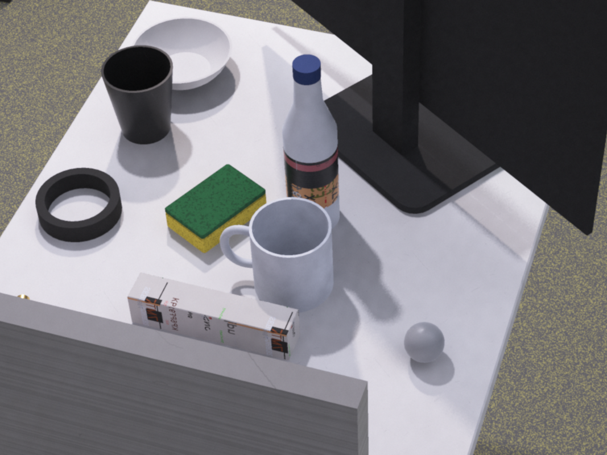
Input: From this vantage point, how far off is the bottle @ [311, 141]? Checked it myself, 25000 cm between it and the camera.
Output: I think there's been a mix-up: it looks like 163 cm, not 25000 cm.
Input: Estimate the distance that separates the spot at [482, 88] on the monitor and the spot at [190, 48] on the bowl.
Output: 47 cm.
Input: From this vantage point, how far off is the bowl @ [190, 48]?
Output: 196 cm.
